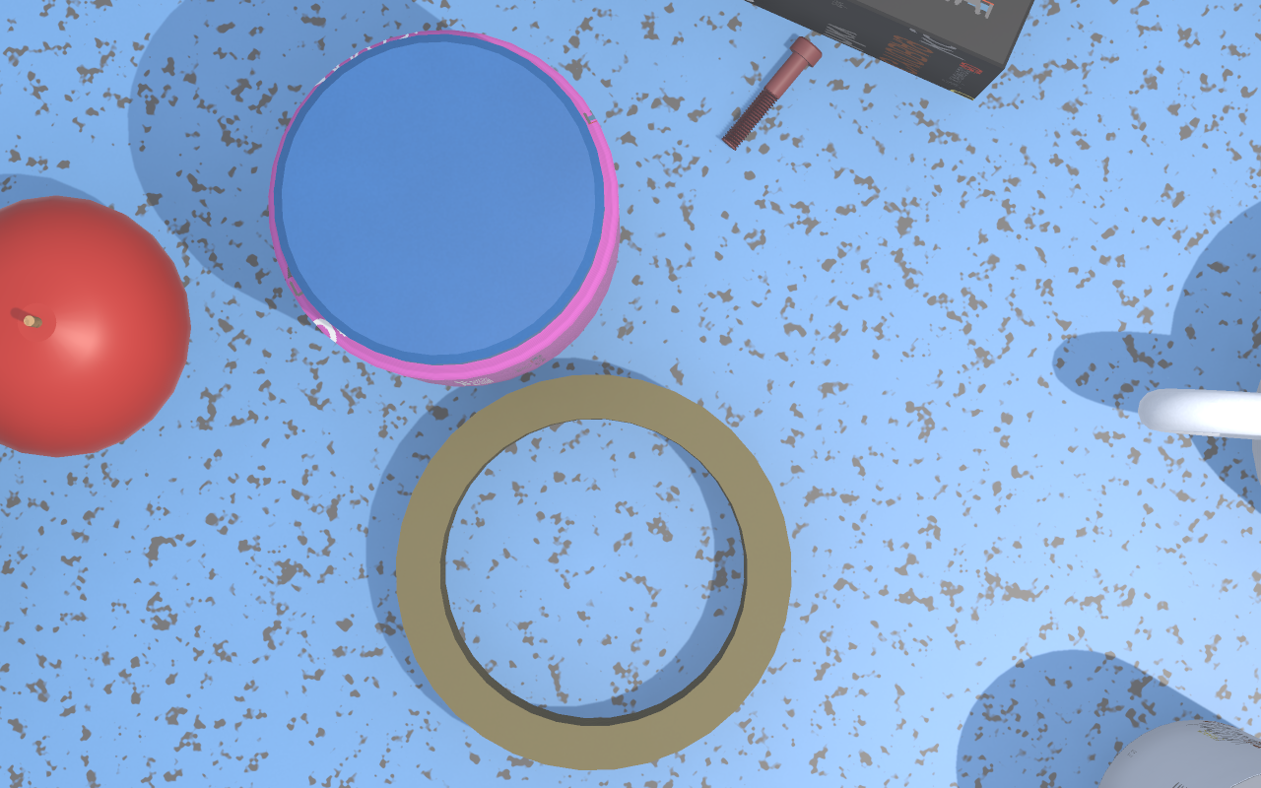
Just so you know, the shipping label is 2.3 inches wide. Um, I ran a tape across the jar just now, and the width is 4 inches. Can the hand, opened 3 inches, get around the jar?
no

